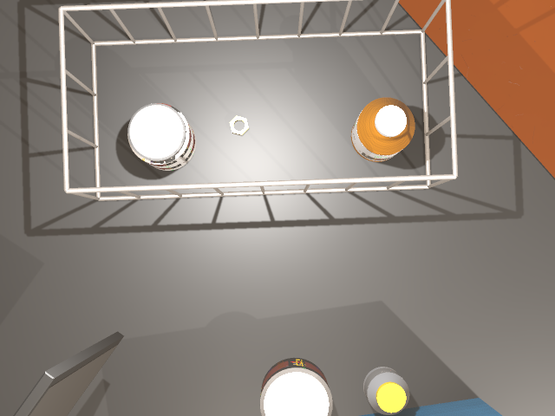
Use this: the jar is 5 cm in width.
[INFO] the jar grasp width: 5 cm
